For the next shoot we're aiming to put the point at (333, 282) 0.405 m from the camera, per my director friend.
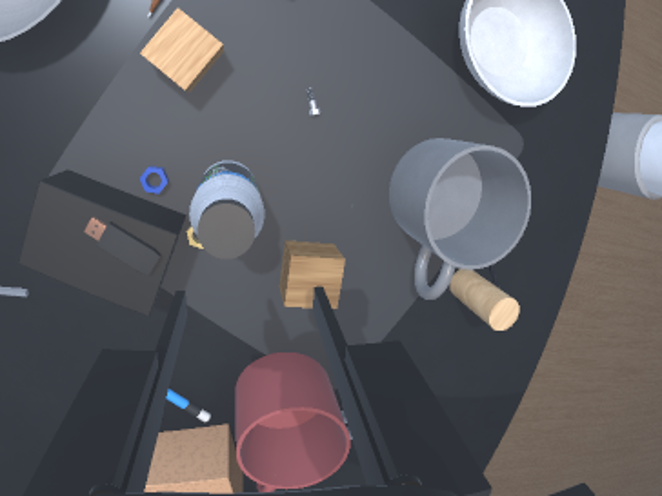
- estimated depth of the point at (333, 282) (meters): 0.362
